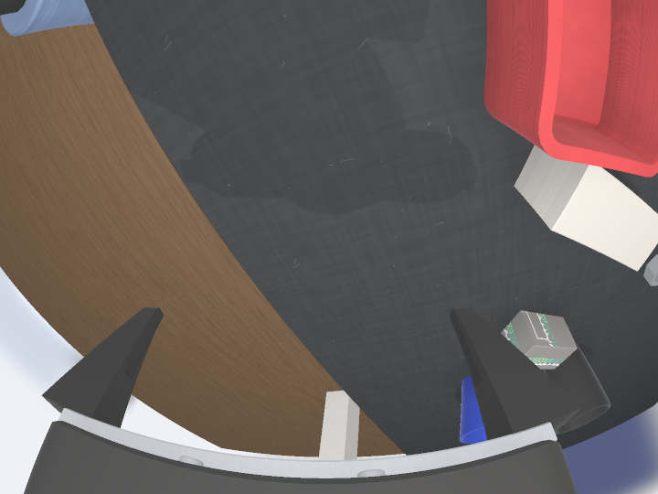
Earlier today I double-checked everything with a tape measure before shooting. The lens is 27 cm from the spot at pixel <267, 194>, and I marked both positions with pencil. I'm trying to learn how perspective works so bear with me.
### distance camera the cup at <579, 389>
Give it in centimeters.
The cup at <579, 389> sits 30 cm from the camera.

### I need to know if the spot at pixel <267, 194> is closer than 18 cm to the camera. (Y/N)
N.

